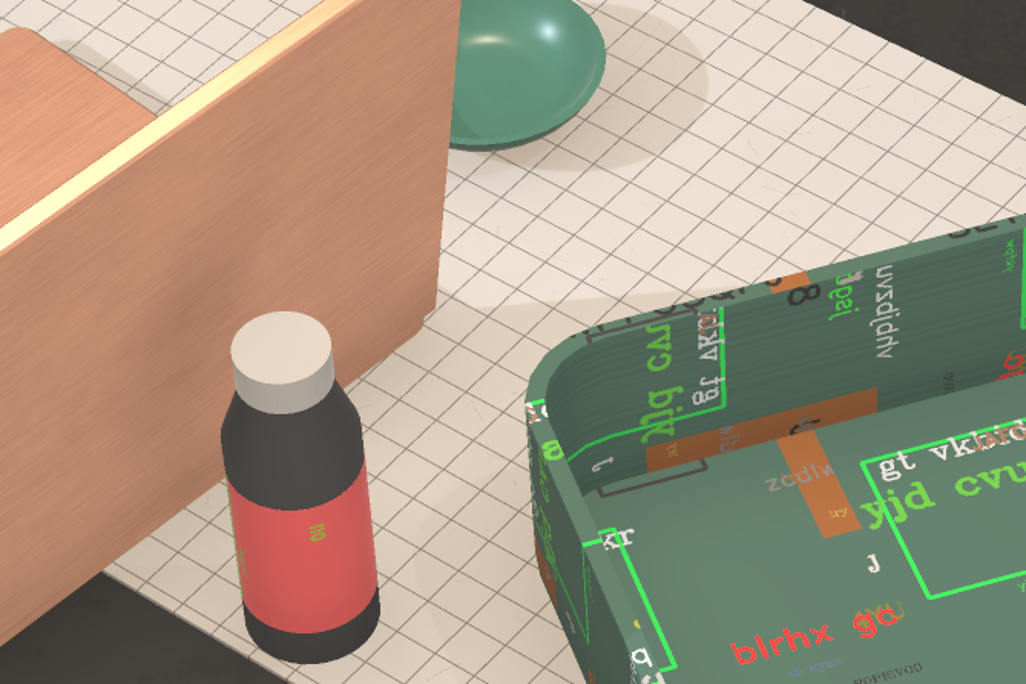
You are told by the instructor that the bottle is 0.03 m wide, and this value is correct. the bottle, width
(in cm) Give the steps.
Physical size ~ 3.0 cm, as given
There's nothing to calculate: the width is 3.0 cm.
